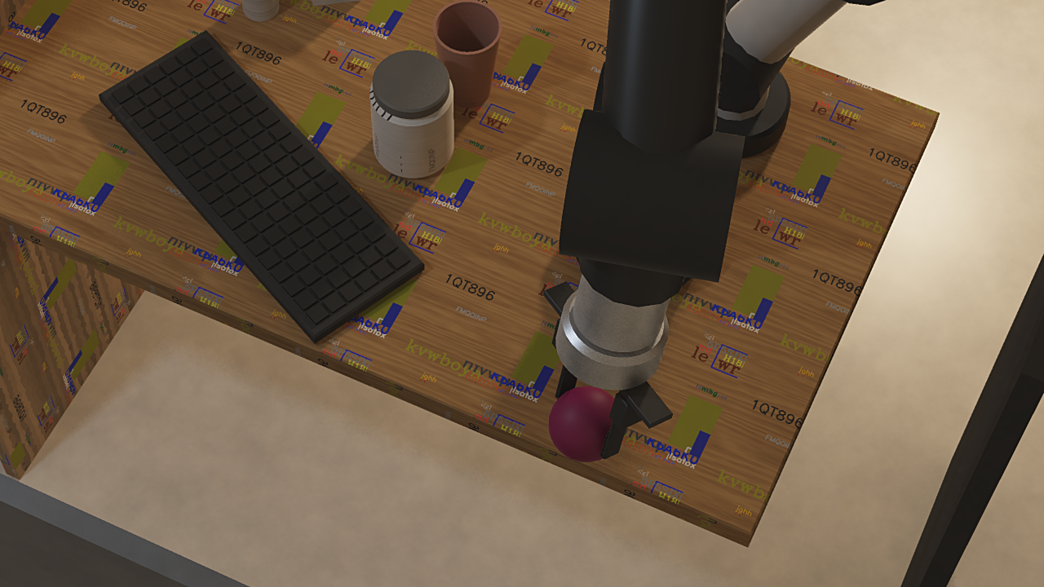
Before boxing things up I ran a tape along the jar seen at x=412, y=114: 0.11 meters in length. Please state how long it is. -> 0.11 meters
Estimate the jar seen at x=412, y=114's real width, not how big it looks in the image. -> 0.07 meters
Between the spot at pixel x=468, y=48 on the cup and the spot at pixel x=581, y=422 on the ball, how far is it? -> 0.57 meters
